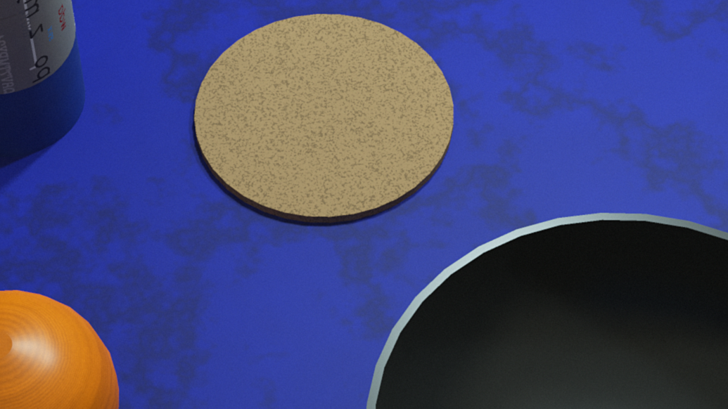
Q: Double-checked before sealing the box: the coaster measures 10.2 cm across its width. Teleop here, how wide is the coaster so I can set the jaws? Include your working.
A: Physical size ≈ 10.2 cm (as stated)
Answer: 10.2 cm
